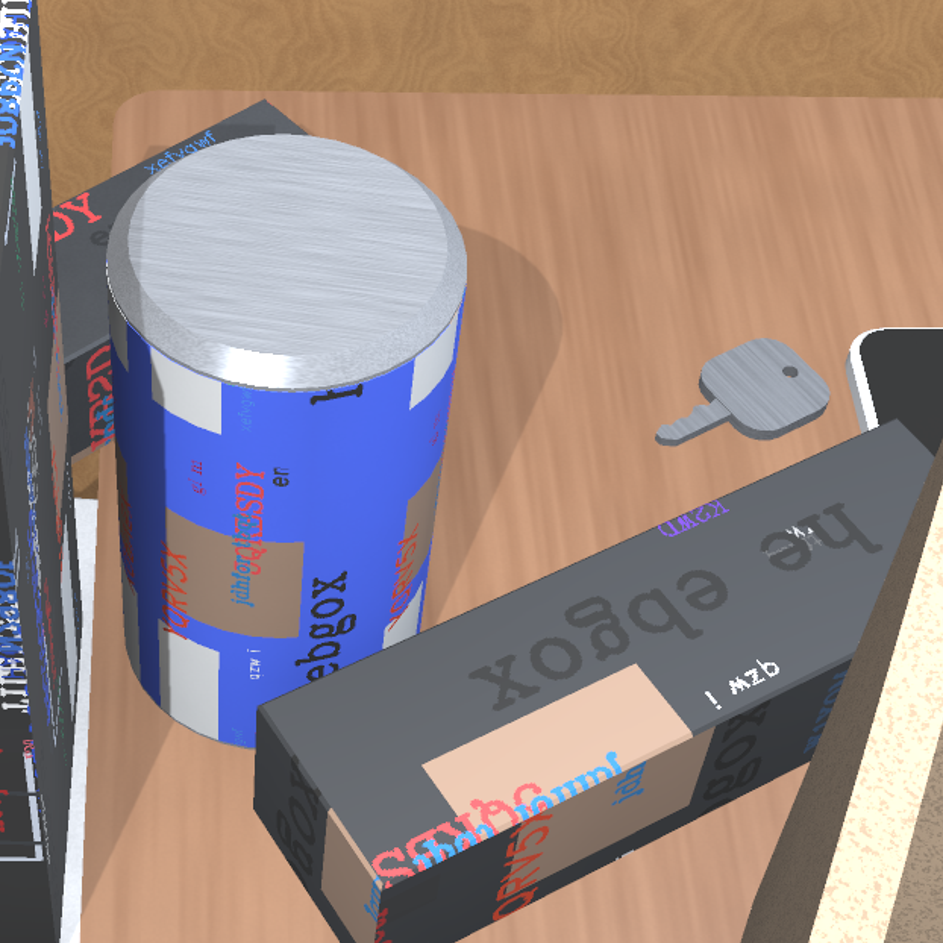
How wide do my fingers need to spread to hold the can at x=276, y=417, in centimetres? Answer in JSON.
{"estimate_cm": 6.3}
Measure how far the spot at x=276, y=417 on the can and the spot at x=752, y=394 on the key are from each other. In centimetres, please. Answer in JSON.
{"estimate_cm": 19.4}
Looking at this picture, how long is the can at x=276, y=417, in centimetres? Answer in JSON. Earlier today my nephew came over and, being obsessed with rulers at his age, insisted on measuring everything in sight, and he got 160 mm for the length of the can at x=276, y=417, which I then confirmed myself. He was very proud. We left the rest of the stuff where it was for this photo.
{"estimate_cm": 16}
